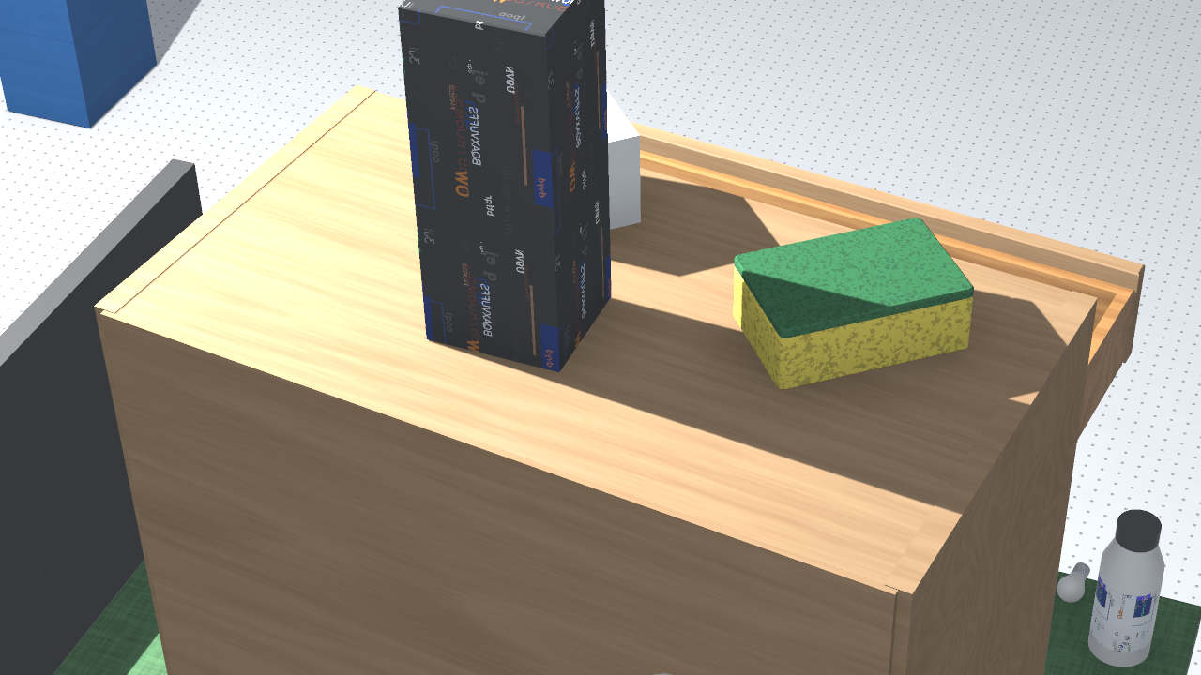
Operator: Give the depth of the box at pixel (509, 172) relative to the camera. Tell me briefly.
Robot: Approximately 1.099 meters.
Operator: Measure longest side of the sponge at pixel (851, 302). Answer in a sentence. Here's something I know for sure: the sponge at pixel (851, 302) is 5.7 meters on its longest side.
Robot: 5.7 meters can't be right. It looks like about 0.119 meters.
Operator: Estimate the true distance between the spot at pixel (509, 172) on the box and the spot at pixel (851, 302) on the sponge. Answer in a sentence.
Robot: It comes to 0.187 meters.
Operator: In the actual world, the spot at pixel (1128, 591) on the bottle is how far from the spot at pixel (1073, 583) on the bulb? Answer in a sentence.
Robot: It comes to 0.088 meters.
